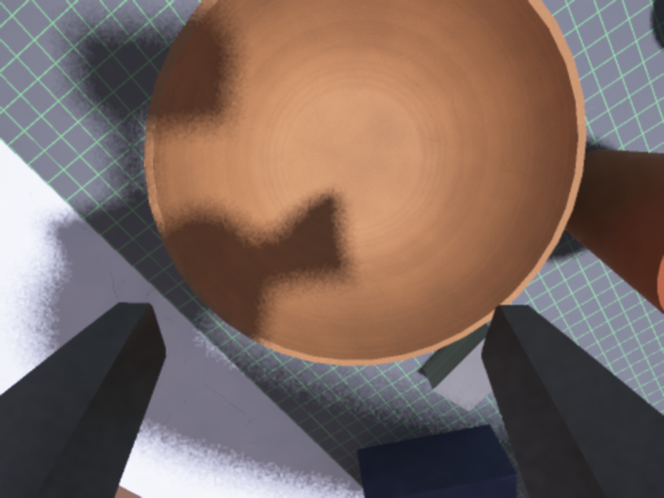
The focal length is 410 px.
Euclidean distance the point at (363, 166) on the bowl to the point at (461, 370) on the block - 13 cm
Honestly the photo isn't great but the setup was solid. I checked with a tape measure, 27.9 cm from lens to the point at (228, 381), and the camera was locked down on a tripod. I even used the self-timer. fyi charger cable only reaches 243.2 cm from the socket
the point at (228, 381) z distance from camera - 27.9 cm
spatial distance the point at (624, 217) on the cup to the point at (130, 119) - 23.6 cm
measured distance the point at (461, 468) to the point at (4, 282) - 31 cm
